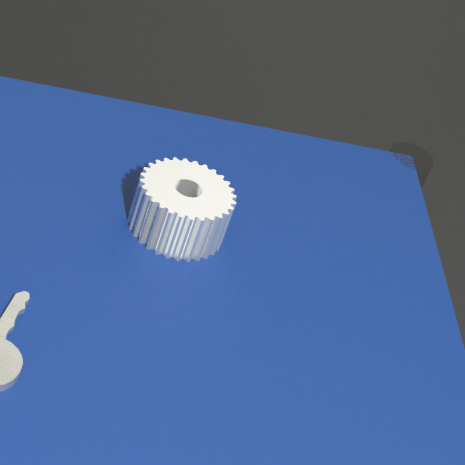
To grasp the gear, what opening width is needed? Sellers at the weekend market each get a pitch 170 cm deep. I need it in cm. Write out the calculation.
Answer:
Depth ≈ 55.7 cm
Edge pixels: (135, 192), (227, 226)
Apparent size = √((227 - 135)² + (226 - 192)²) = 98 px
Focal length ≈ 1470 px
Real size = depth × apparent size / focal length = 55.7 × 98 / 1470 = 3.7 cm
